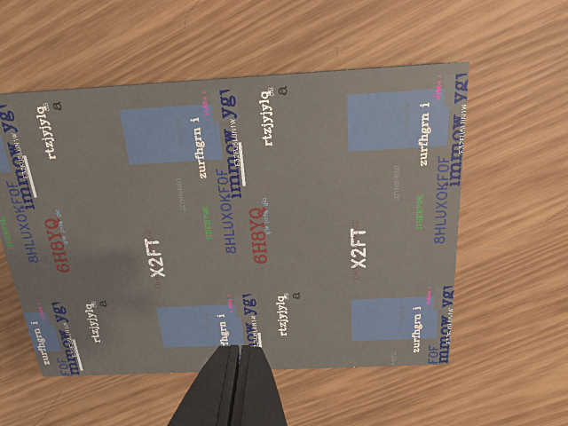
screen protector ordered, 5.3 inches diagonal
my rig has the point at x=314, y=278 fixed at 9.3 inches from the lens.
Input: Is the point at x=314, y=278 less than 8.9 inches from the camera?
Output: no
